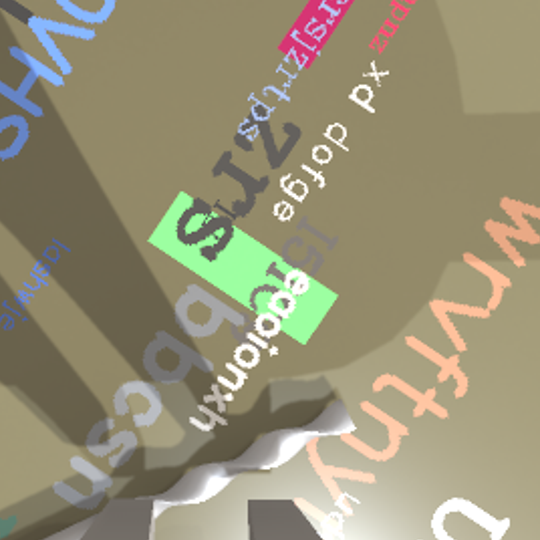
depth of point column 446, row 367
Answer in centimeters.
~10.9 cm
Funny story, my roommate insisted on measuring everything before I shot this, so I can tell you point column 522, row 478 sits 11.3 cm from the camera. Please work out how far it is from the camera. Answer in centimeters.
11.3 cm
